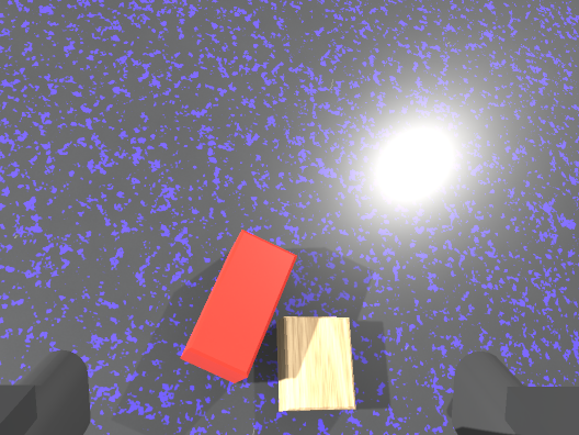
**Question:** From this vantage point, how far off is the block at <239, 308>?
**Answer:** 22.9 centimeters

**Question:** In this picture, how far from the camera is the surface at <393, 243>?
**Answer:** 29.4 centimeters

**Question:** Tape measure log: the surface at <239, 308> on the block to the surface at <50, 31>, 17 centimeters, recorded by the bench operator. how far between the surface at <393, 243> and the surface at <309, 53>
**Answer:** 11.4 centimeters

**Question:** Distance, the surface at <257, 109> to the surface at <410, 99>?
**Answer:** 8.9 centimeters

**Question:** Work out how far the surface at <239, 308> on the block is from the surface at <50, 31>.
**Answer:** 17 centimeters

